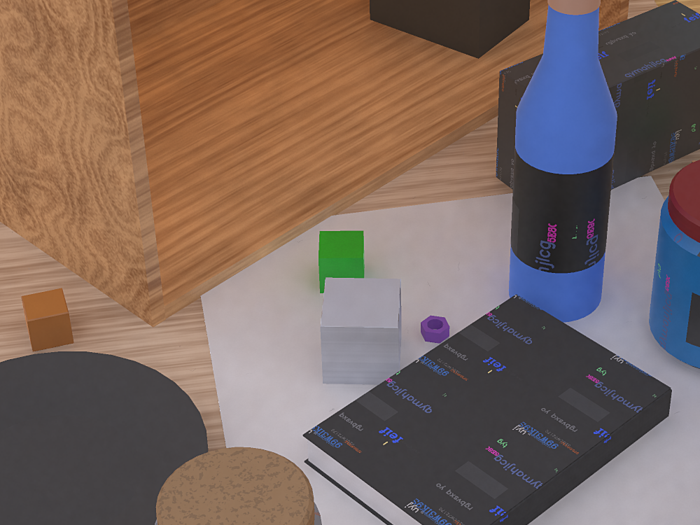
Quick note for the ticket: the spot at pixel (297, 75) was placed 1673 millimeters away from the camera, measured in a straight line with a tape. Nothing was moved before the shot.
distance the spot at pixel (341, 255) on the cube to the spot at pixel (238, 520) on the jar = 465 millimeters
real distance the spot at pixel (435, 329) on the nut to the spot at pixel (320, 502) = 213 millimeters
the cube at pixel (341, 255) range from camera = 1401 millimeters
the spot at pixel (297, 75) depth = 1673 millimeters
